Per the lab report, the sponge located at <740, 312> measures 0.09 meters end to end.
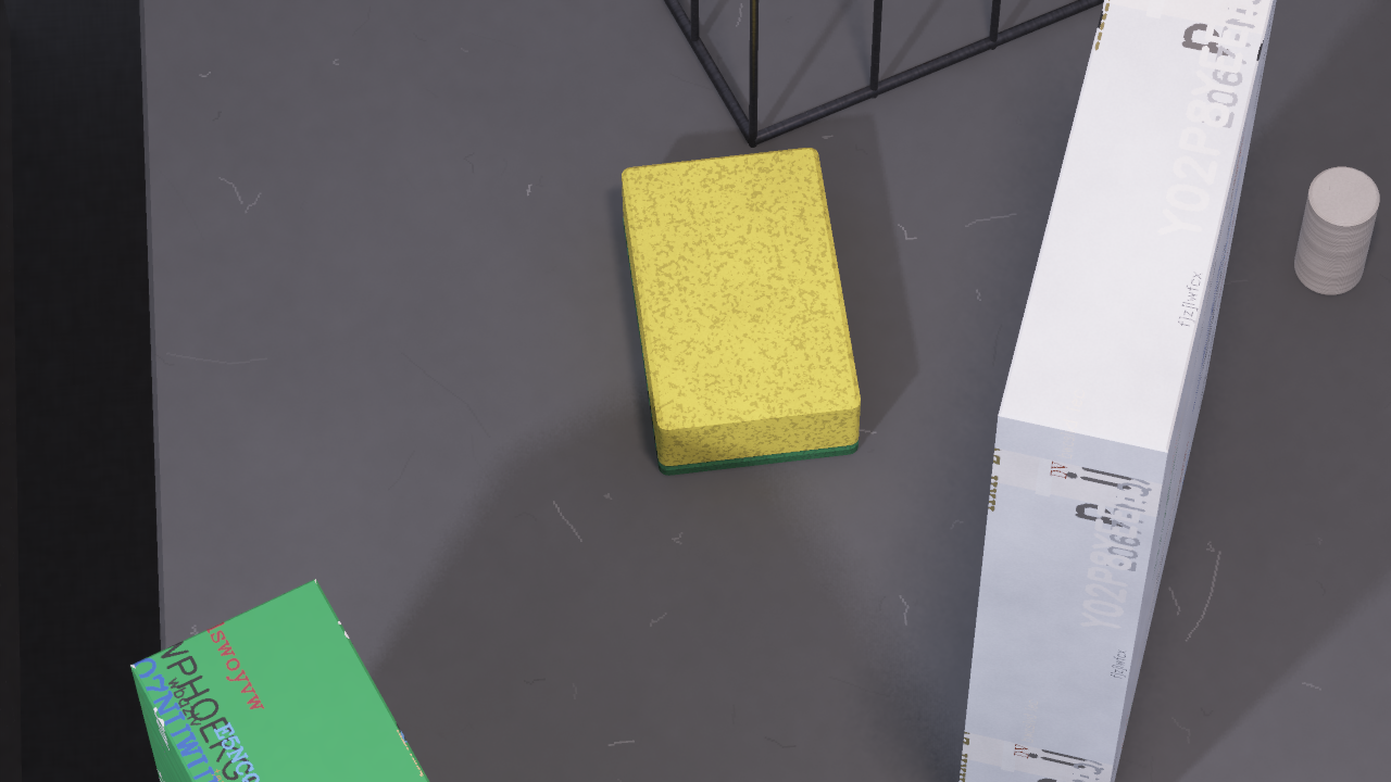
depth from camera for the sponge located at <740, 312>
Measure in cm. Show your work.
Real span = 9.0 cm (from the question)
Edge pixels: (719, 157), (763, 464)
Span in pixels = √((763 − 719)² + (464 − 157)²) = 310 px
Focal length ≈ 4450 px
Distance from the camera = focal length × real span / span in pixels = 4450 × 9.0 / 310 = 129.2 cm
